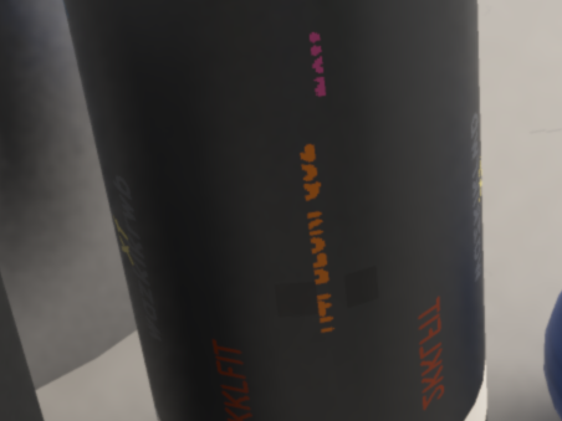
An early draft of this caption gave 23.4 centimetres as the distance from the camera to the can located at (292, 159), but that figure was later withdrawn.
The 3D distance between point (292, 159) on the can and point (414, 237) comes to 2.4 centimetres.
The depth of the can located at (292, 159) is 17.8 centimetres.
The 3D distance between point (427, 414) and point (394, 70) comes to 6.2 centimetres.
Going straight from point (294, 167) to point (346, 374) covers 3.7 centimetres.
